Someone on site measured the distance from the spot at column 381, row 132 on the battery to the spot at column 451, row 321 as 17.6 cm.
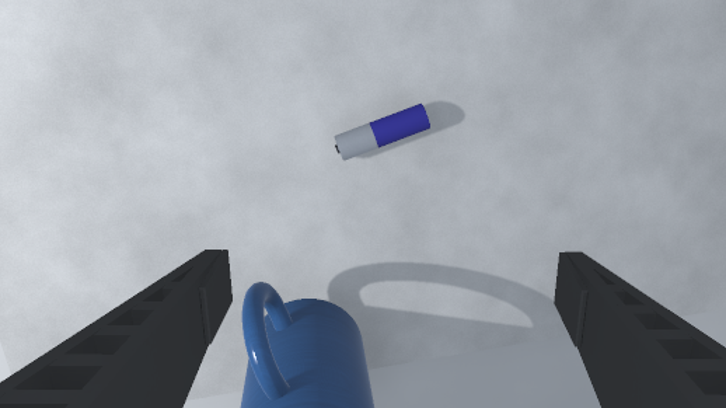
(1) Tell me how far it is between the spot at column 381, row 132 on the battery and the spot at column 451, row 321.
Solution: 17.6 cm
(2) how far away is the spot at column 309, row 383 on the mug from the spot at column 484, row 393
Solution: 22.1 cm
